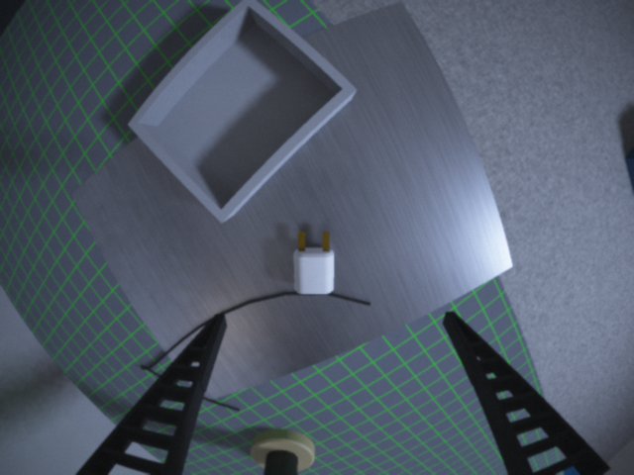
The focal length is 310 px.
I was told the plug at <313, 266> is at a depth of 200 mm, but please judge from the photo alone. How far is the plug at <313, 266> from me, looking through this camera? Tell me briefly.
I'd say 272 mm.
